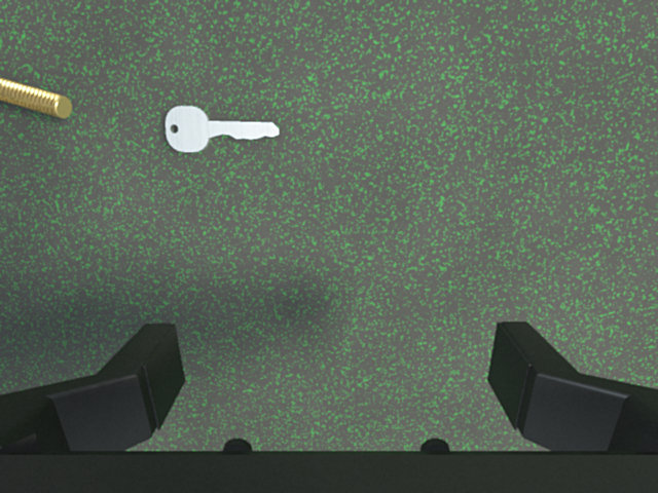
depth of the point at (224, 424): 211 mm
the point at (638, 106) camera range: 161 mm
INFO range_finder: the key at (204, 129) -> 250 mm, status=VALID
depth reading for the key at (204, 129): 250 mm
